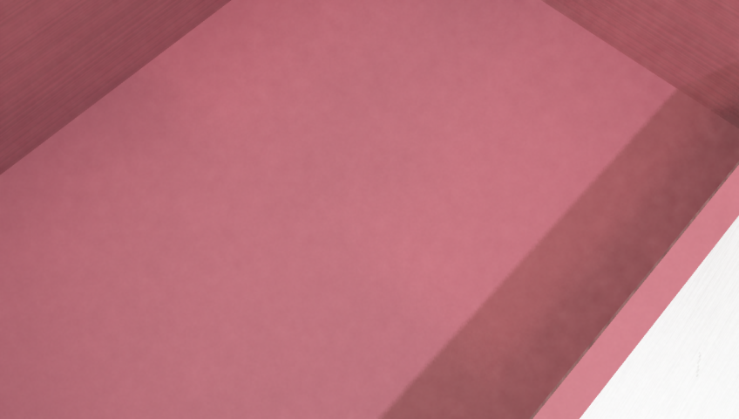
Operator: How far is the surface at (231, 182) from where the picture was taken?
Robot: 0.239 metres.
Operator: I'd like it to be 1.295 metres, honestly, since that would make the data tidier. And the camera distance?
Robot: 0.239 metres.
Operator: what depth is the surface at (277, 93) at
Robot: 0.255 metres.
